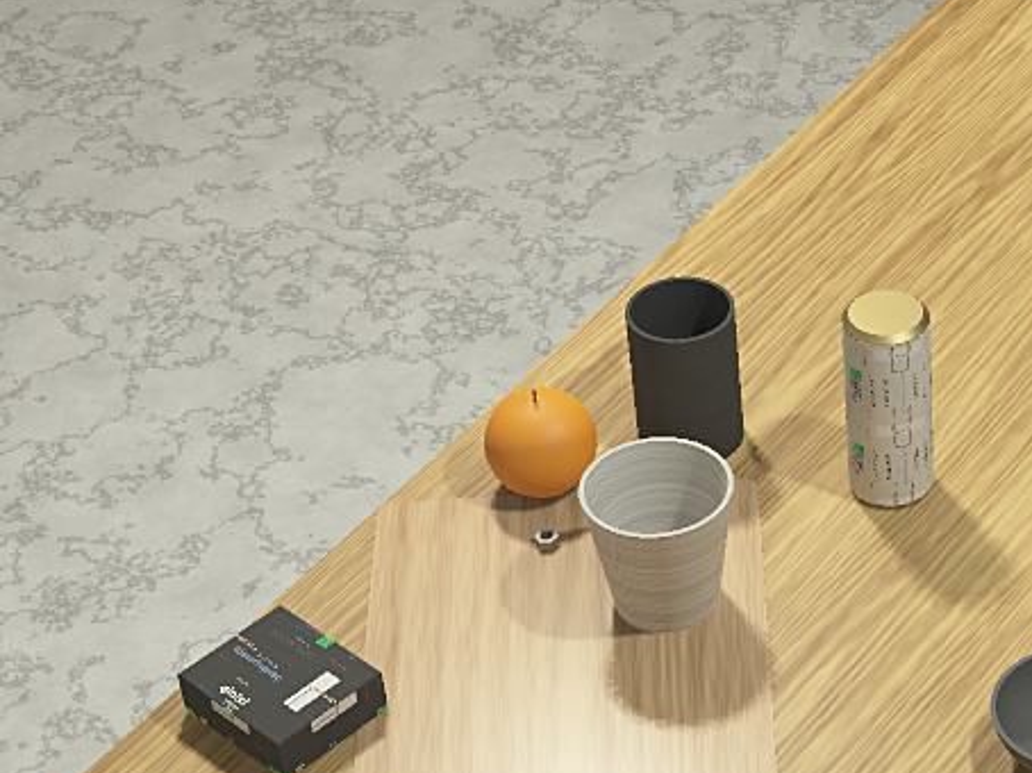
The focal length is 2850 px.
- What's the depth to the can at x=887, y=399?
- 171cm, roughly.
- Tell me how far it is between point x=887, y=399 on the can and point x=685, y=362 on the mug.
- Somewhere around 13cm.
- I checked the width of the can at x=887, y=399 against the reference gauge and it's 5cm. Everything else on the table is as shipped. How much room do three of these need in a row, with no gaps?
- That comes to 15cm.
